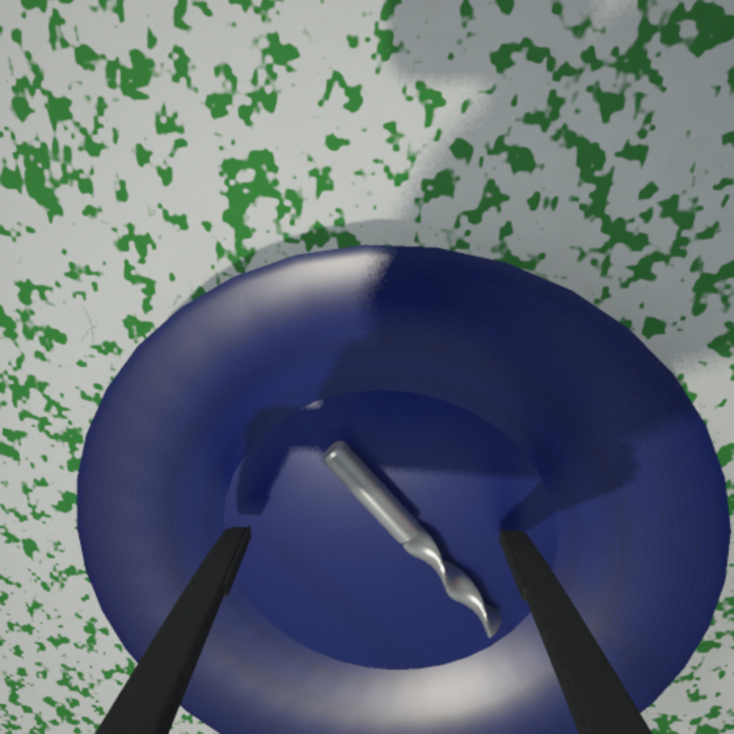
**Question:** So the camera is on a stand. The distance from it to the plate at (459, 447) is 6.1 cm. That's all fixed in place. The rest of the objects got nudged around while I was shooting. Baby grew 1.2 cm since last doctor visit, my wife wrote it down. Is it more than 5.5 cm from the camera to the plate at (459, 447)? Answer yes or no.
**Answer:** Yes.

